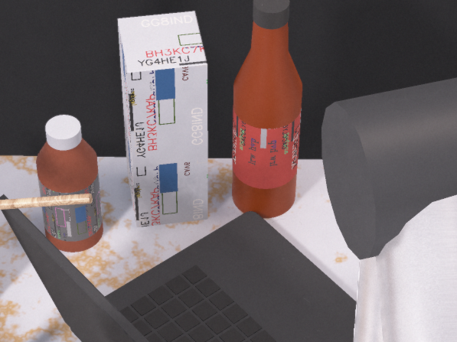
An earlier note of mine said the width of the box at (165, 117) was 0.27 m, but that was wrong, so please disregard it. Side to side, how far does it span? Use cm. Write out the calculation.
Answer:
Depth ≈ 124.3 cm
Endpoints: (124, 121), (206, 116)
Apparent size = √((206 - 124)² + (121 - 116)²) = 82 px
Focal length ≈ 1450 px
Physical size = depth × apparent size / focal length = 124.3 × 82 / 1450 = 7.0 cm
